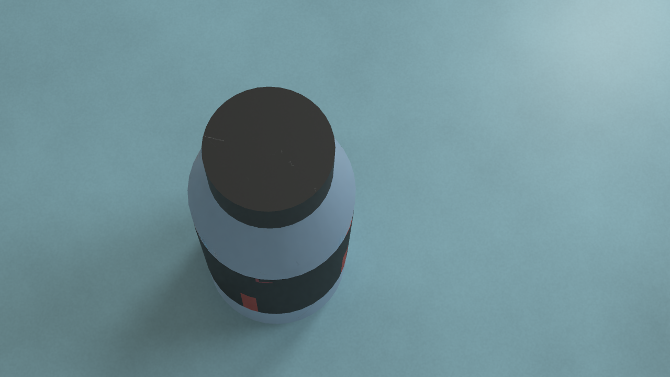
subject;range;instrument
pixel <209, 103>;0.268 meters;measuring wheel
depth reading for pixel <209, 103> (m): 0.268
